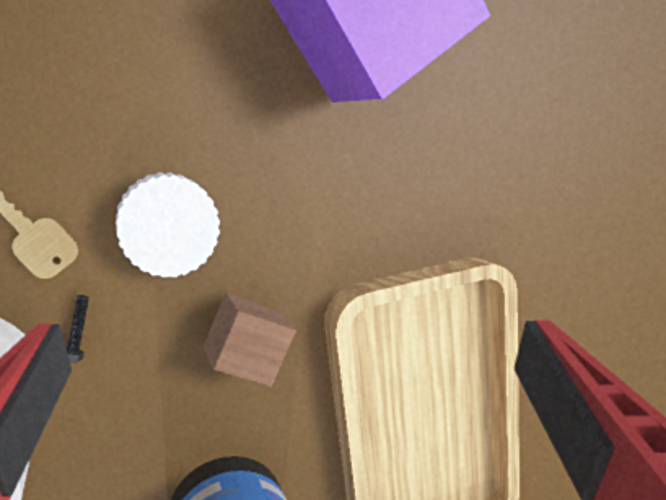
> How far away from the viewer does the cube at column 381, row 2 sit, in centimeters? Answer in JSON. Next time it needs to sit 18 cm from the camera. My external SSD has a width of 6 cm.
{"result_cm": 23.8}
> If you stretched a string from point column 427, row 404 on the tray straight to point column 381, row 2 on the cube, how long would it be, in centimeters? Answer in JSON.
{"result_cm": 22.6}
